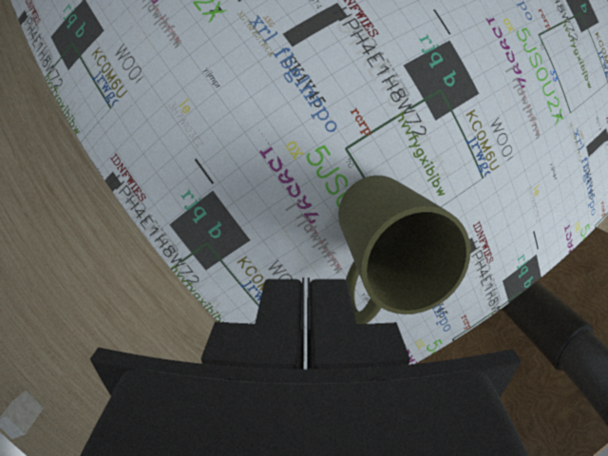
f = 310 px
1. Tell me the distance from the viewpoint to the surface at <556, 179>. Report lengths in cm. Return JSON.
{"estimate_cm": 25.5}
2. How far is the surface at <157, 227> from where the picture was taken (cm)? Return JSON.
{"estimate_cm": 26.5}
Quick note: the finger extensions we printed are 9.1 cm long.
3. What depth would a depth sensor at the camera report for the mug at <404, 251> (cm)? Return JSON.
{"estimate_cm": 24.5}
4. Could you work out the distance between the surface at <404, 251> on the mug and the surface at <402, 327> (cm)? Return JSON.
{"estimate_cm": 10.8}
